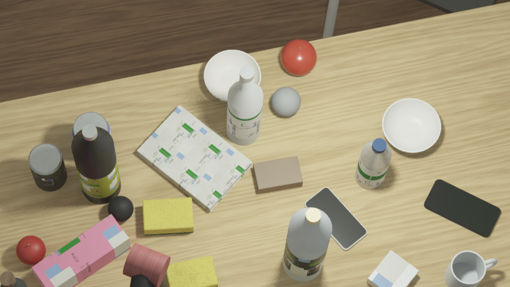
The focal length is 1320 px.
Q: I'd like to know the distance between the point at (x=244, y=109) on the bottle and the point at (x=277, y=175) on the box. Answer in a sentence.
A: I'd say 0.2 meters.
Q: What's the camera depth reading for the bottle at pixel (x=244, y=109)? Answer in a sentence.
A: The depth is 2.79 meters.
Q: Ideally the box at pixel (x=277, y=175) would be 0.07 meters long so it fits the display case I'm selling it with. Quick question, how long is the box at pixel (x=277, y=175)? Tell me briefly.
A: 0.1 meters end to end.
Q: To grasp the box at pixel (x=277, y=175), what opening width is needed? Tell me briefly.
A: Probably around 0.07 meters.
